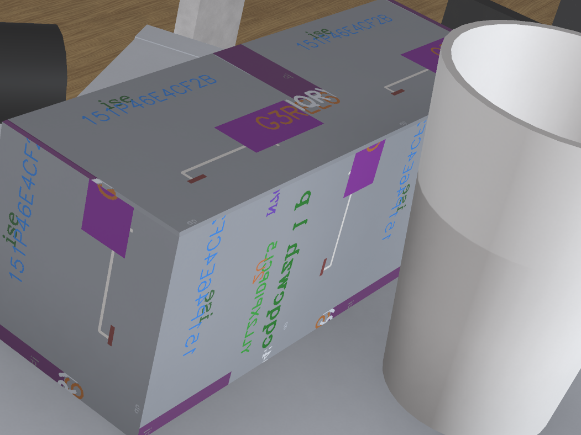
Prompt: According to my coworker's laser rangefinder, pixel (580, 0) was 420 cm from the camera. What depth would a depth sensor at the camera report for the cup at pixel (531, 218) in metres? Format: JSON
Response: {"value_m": 0.341}

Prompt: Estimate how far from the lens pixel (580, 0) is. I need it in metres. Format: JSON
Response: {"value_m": 4.2}

